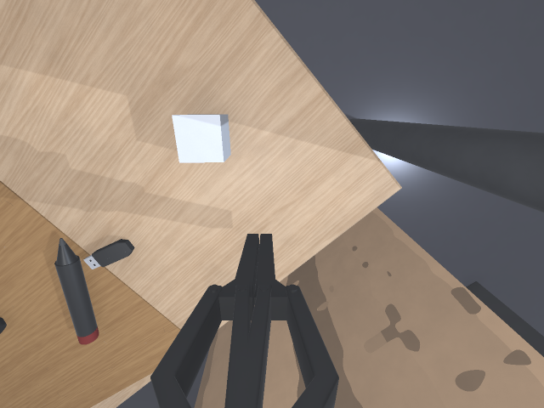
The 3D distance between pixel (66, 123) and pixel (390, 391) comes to 555 mm.
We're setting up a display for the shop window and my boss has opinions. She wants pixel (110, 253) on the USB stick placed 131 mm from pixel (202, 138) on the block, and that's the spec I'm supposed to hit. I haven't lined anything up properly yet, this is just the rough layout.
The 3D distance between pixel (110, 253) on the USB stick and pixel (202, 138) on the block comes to 142 mm.
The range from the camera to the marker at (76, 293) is 212 mm.
